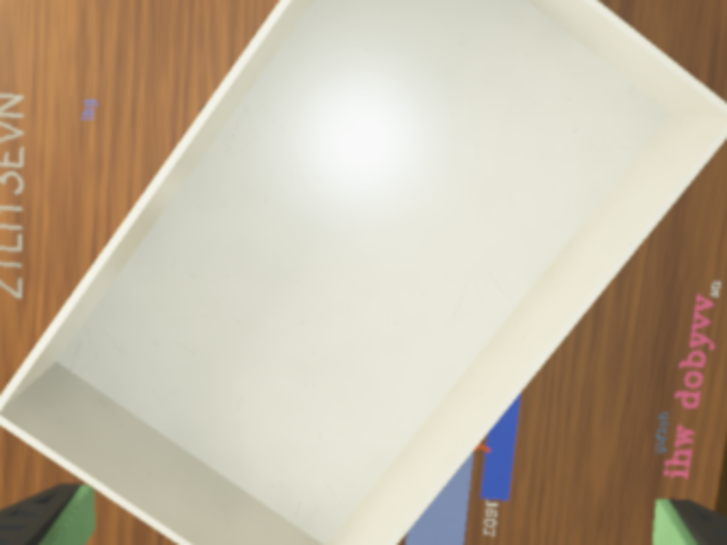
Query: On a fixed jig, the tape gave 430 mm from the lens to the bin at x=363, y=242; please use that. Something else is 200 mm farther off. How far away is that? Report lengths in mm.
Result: 630 mm
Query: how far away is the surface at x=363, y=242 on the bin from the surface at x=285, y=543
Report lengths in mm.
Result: 160 mm
